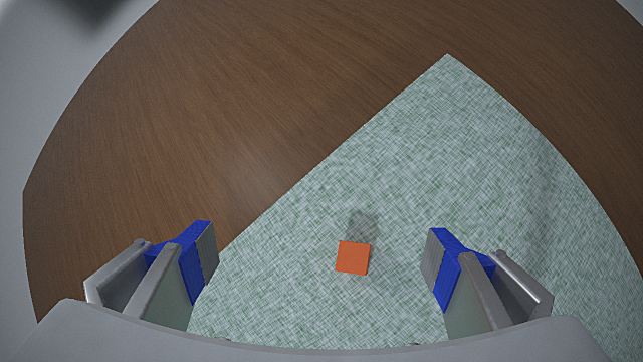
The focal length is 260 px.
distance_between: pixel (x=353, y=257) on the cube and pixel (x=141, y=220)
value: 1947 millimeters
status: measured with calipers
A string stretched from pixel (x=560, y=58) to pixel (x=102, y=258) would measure 4137 millimeters.
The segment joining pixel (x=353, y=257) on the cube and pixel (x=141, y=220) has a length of 1947 millimeters.
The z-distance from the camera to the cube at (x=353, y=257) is 391 millimeters.
